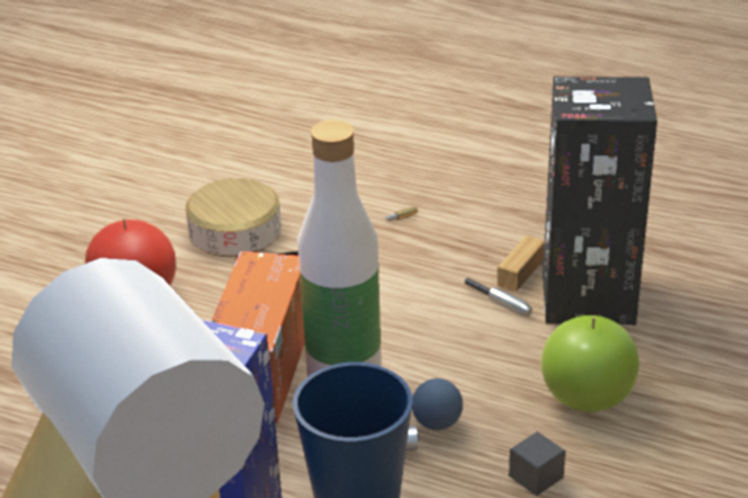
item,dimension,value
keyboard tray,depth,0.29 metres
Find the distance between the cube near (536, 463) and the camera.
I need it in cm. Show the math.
Physical size ≈ 4.3 cm
Edge pixels: (514, 447), (560, 480)
Size in pixels = √((560 − 514)² + (480 − 447)²) = 57 px
Focal length ≈ 1470 px
Distance = focal length × physical size ÷ size in pixels = 1470 × 4.3 ÷ 57 = 110.9 cm
